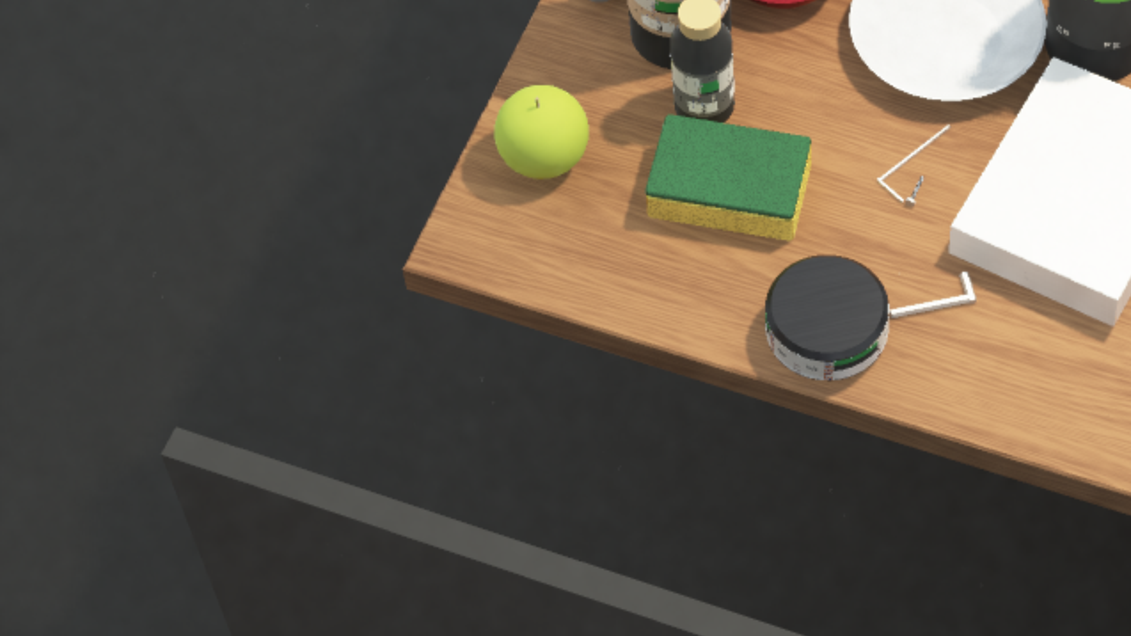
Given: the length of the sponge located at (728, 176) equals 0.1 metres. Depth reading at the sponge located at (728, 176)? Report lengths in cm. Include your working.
Real size = 10.0 cm, as given
Edge pixels: (652, 164), (804, 189)
Size in the image = √((804 - 652)² + (189 - 164)²) = 154 px
Focal length ≈ 2840 px
Depth = focal length · real size / size in the image = 2840 · 10.0 / 154 = 184.4 cm
